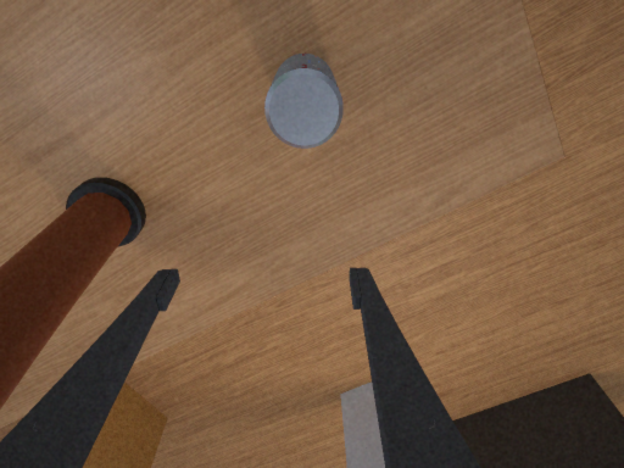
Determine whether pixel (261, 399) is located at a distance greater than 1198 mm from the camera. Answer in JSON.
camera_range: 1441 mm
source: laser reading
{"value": true}
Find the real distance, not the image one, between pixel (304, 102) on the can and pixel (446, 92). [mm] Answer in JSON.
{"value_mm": 155}
